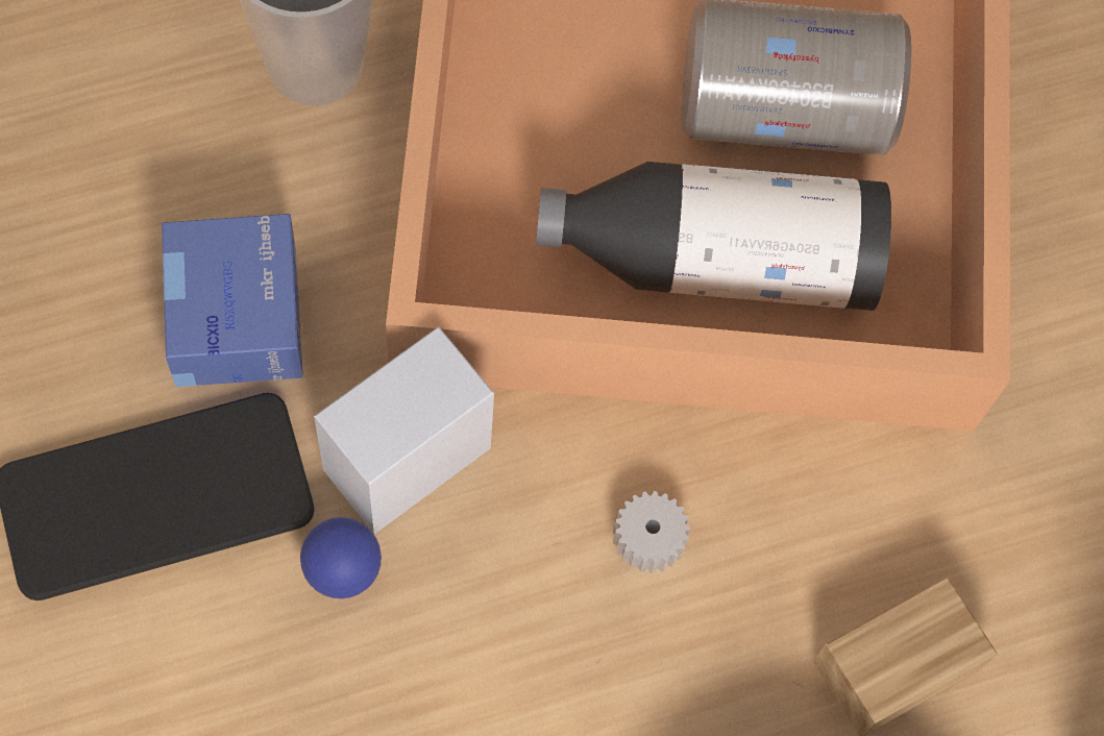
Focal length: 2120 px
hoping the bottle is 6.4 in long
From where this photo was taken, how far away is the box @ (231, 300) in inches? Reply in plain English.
It's roughly 41.8 in from the lens.
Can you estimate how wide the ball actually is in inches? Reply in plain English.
Roughly 1.5 in.
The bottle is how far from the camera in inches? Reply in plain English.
The camera is 41.3 in from the bottle.
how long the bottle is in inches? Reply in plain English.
Somewhere around 6.9 in.
